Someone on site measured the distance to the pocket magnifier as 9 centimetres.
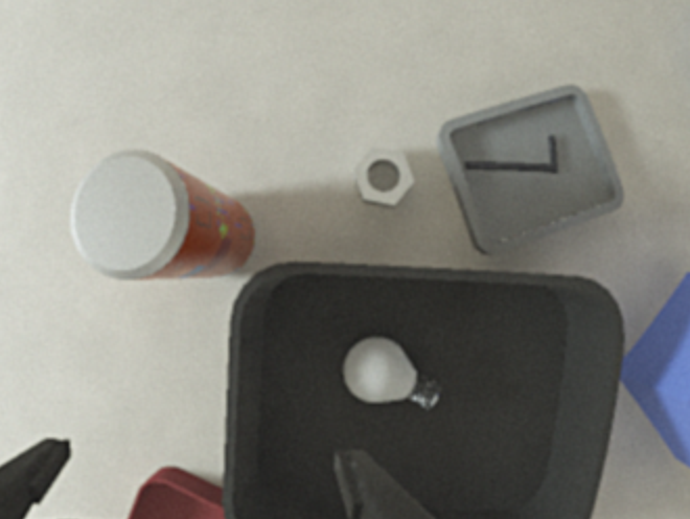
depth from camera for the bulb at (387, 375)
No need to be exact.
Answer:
~27 centimetres
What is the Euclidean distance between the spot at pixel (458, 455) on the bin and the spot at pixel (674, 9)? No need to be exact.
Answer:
~38 centimetres
